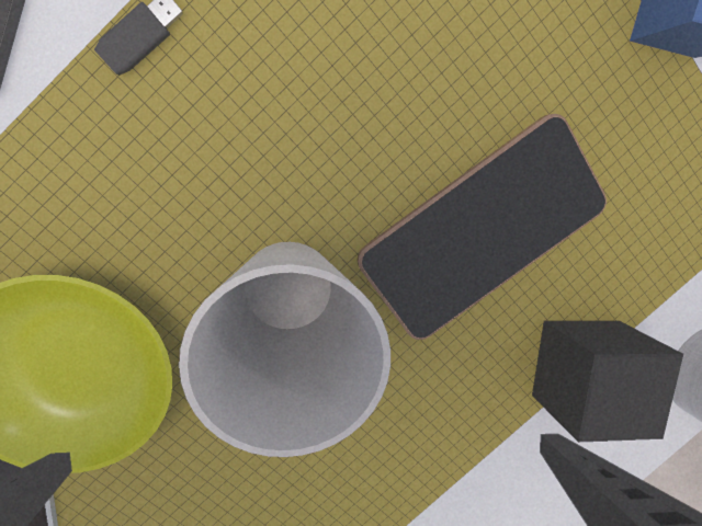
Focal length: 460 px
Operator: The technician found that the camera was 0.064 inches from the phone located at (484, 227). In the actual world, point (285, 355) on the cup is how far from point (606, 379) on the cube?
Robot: Approximately 7.2 inches.
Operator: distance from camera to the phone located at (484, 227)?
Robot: 0.064 inches can't be right. It looks like about 11 inches.
